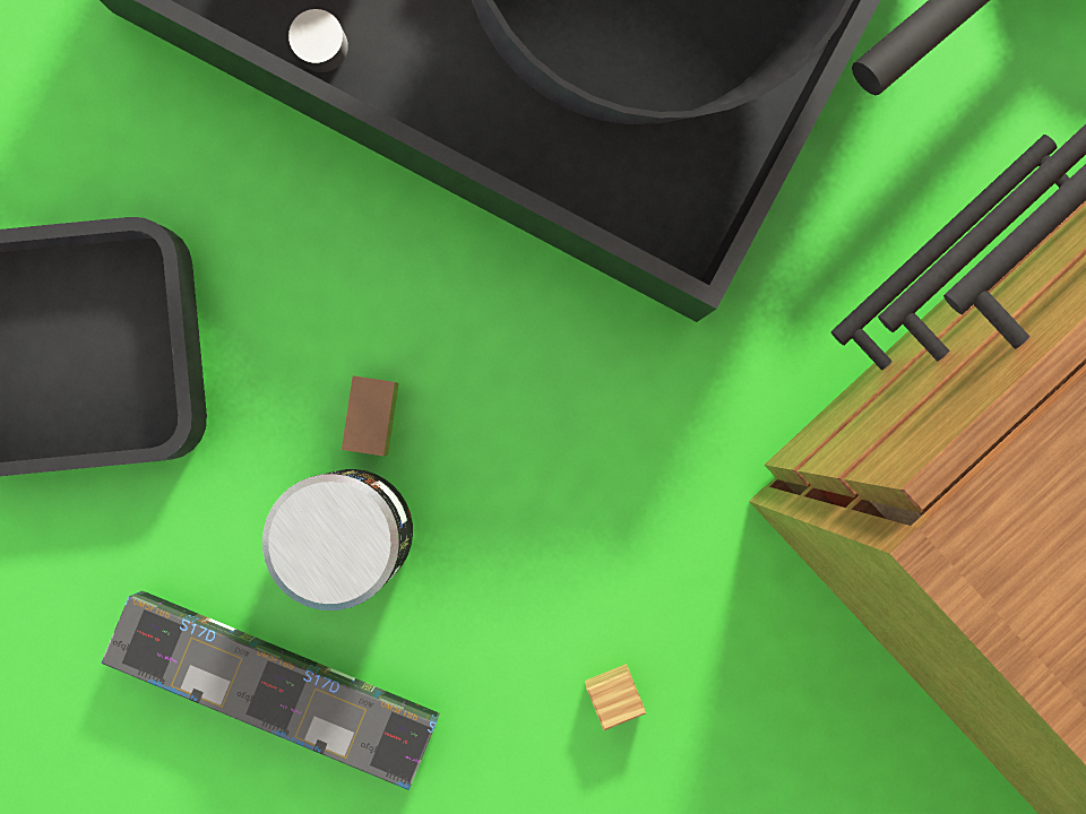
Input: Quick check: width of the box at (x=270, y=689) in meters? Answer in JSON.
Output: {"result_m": 0.047}
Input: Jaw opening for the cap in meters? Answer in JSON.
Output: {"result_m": 0.031}
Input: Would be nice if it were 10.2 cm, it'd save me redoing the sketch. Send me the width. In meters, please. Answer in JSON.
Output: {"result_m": 0.031}
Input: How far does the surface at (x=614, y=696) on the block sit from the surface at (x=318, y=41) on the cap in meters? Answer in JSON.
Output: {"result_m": 0.421}
